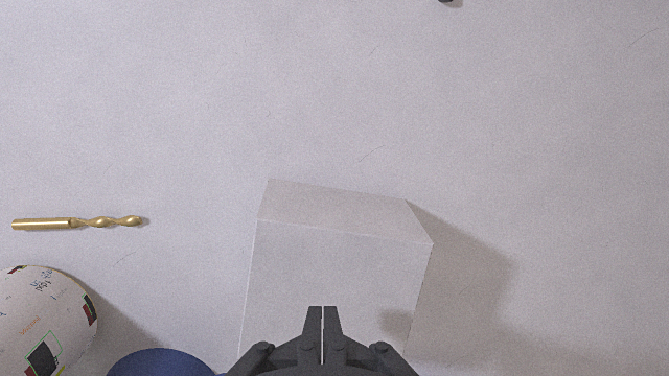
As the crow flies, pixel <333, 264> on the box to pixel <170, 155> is 0.121 m.
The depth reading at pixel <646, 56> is 0.246 m.
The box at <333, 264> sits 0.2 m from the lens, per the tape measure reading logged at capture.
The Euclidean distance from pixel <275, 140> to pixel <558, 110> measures 0.172 m.
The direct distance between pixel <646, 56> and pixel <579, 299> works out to 0.164 m.
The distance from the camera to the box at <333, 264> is 0.2 m.
